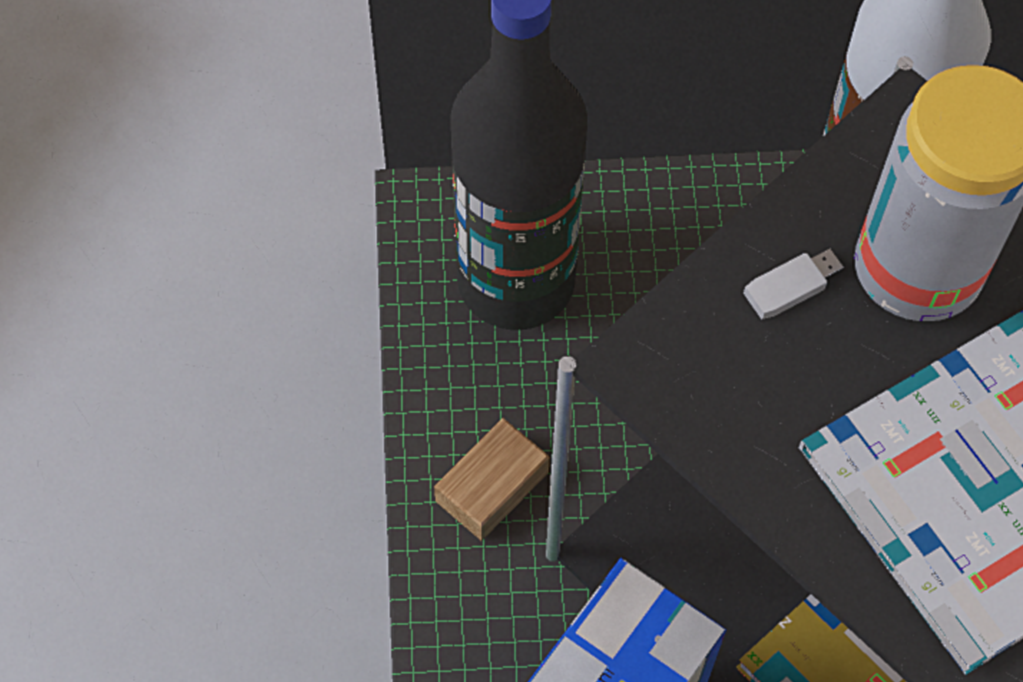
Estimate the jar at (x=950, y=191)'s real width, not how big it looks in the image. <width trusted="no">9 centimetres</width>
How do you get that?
Depth ≈ 82.9 cm
Edge pixels: (887, 162), (1013, 224)
Size in the image = √((1013 − 887)² + (224 − 162)²) = 140 px
Focal length ≈ 1900 px
True size = depth × size in the image ÷ focal length = 82.9 × 140 ÷ 1900 = 6.1 cm
